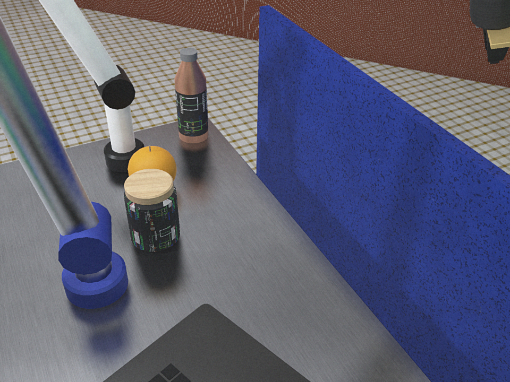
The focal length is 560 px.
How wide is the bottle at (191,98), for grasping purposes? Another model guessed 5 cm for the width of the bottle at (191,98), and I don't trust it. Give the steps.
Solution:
Depth ≈ 101.6 cm
Edges: (176, 96), (206, 94)
Span in pixels = √((206 − 176)² + (96 − 94)²) = 30 px
Actual span = depth × span in pixels ÷ focal length = 101.6 × 30 ÷ 560 = 5.4 cm
